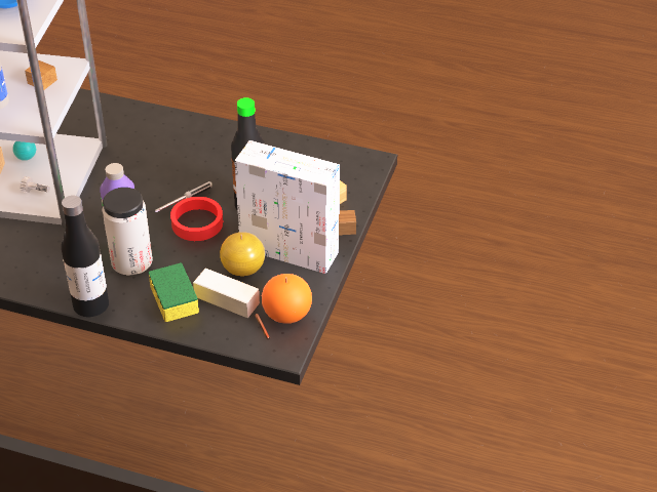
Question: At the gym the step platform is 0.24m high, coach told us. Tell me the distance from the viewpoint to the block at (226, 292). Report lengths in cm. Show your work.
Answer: Actual size ≈ 5.1 cm
Endpoints: (220, 307), (231, 278)
Size in the image = √((231 − 220)² + (307 − 278)²) = 31 px
Focal length ≈ 1220 px
Distance = focal length × actual size / size in the image = 1220 × 5.1 / 31 = 200.7 cm
